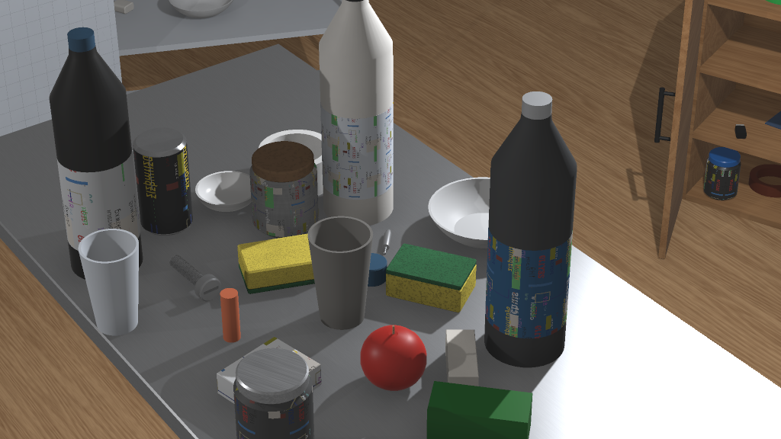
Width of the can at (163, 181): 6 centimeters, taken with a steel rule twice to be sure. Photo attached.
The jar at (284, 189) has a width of 7 centimeters.
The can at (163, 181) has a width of 6 centimeters.
